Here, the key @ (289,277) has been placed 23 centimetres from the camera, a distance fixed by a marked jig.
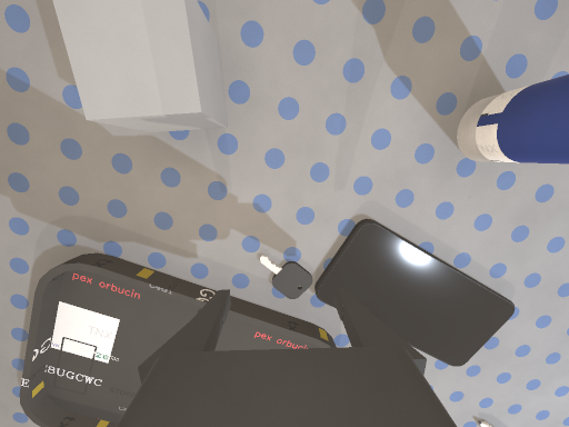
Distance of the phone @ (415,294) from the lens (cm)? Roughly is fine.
23
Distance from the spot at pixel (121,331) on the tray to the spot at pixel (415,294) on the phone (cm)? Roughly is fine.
33
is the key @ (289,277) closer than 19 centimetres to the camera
no
